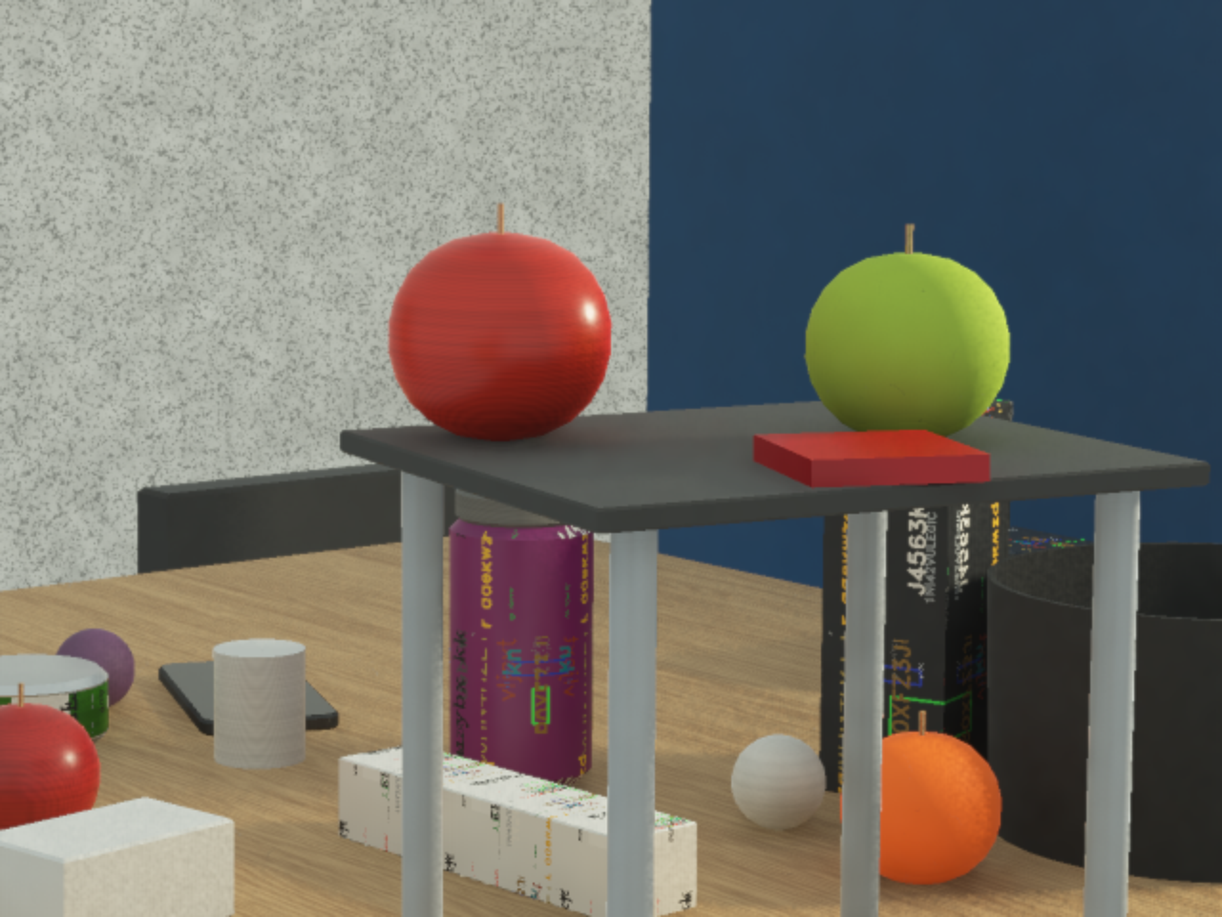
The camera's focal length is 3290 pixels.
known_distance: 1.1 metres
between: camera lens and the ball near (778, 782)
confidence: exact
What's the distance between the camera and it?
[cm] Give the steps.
Distance = 110.0 cm (from the question)
Answer: 110.0 cm
